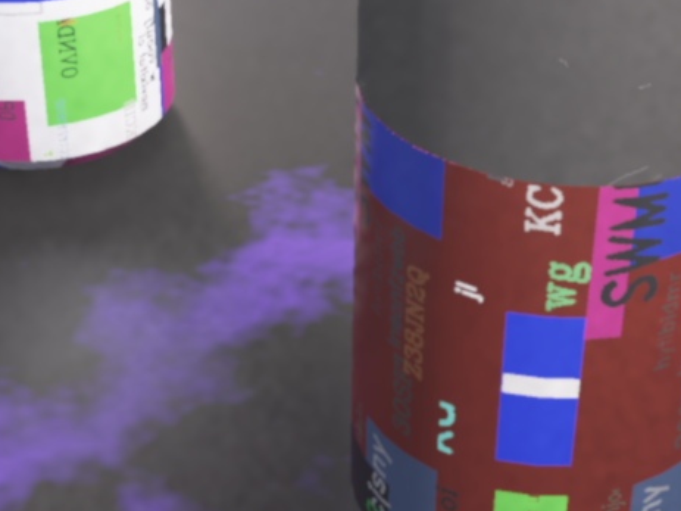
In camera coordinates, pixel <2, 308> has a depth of 14.9 inches.
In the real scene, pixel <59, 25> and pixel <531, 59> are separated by 8.9 inches, point to point.
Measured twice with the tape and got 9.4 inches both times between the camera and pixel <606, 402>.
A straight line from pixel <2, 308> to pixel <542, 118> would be 8.5 inches long.
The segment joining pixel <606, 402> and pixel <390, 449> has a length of 1.5 inches.
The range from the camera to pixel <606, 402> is 9.4 inches.
